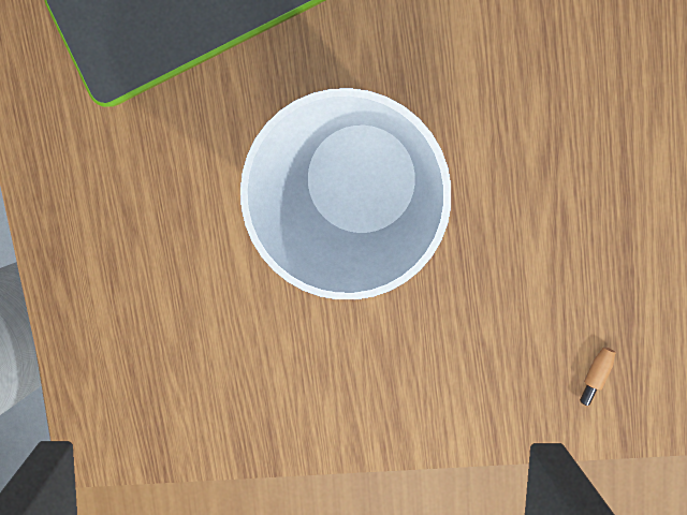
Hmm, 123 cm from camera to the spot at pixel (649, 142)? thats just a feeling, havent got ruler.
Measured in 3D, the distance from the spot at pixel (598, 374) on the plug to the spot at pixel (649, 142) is 12 cm.
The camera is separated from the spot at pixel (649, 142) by 35 cm.
